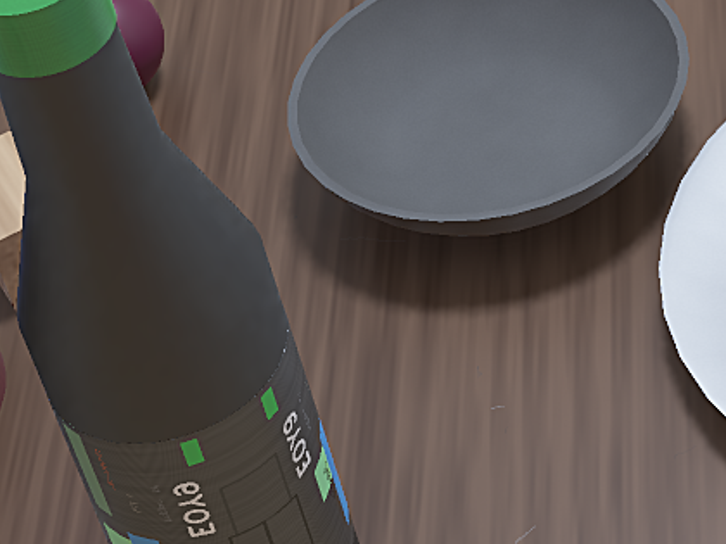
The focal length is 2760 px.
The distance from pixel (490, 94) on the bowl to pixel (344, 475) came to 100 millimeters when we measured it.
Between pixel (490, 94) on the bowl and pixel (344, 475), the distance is 100 millimeters.
